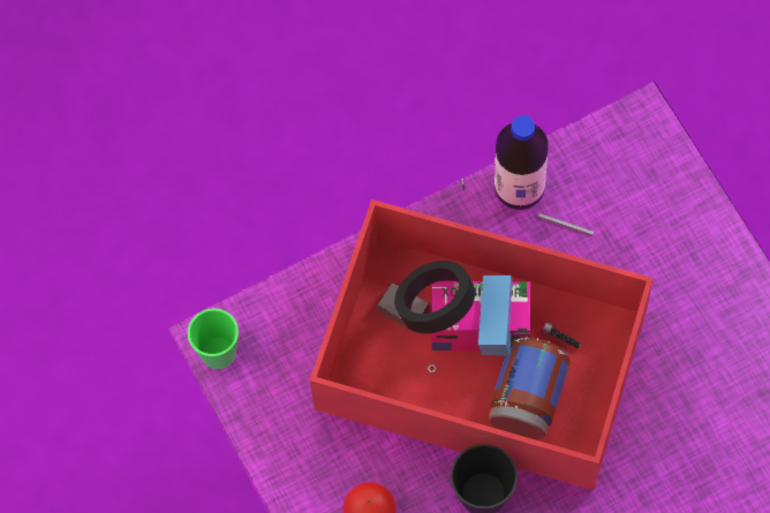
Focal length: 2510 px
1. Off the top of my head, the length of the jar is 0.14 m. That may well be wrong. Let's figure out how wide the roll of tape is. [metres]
0.1
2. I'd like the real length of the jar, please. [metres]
0.12
